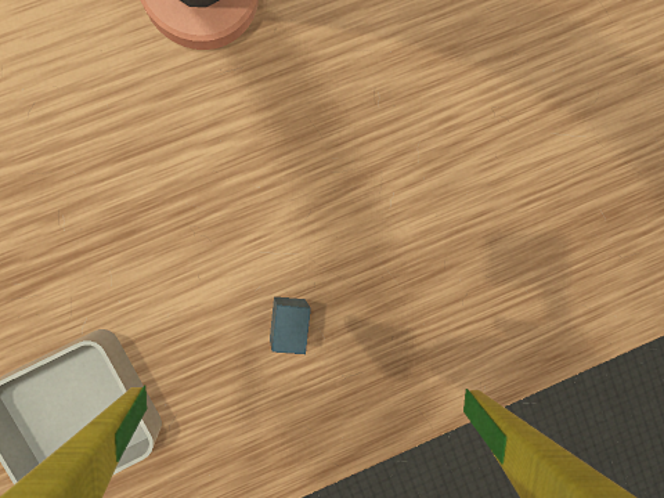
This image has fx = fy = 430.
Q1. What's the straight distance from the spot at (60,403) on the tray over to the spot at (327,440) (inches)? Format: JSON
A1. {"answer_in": 8.6}

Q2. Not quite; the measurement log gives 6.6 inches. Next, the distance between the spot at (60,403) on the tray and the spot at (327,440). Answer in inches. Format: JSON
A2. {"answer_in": 6.6}

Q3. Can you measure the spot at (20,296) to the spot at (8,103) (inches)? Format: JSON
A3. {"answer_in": 4.4}

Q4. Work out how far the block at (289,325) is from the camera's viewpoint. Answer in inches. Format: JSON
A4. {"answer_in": 9.7}

